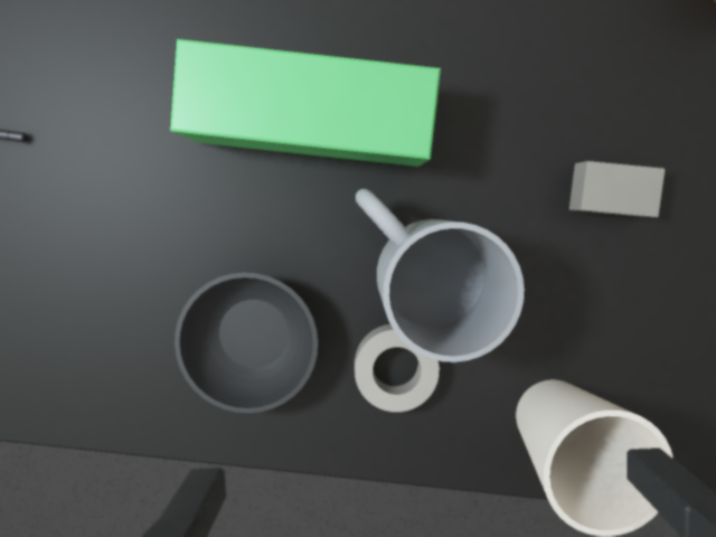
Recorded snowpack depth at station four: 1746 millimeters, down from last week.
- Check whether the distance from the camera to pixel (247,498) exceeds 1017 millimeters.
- yes
